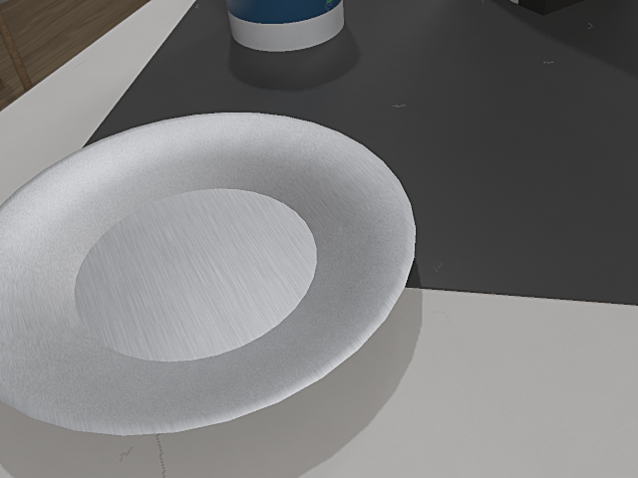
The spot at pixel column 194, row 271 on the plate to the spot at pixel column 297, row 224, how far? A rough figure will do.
4 centimetres
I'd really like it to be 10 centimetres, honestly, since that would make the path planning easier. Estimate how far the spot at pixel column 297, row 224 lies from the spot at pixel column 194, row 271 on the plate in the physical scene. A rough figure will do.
4 centimetres
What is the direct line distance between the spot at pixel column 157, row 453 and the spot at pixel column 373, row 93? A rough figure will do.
19 centimetres
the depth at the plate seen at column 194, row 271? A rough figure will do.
22 centimetres
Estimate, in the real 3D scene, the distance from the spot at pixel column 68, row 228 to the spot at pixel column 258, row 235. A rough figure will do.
7 centimetres
